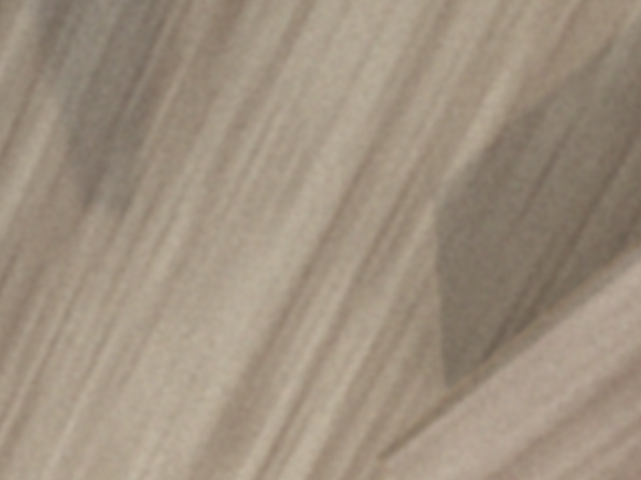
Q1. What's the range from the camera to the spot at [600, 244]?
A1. Looks like 13.5 cm.

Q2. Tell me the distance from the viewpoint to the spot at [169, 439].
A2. The camera is 15.4 cm from the spot at [169, 439].

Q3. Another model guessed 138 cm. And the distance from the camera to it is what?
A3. The spot at [169, 439] sits about 15.4 cm away.

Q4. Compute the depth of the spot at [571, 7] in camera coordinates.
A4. Its depth is about 13.5 cm.

